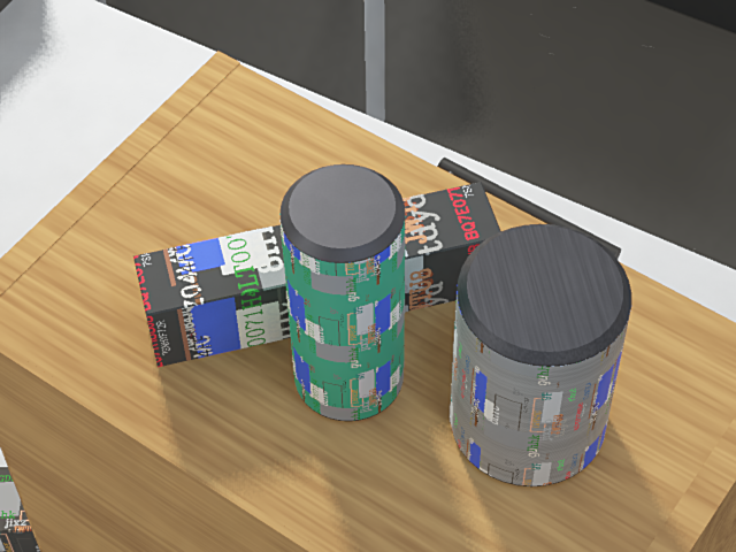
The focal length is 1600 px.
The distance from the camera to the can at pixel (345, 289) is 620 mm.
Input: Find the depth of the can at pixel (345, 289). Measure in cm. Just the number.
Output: 62
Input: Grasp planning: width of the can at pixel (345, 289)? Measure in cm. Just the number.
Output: 4.7
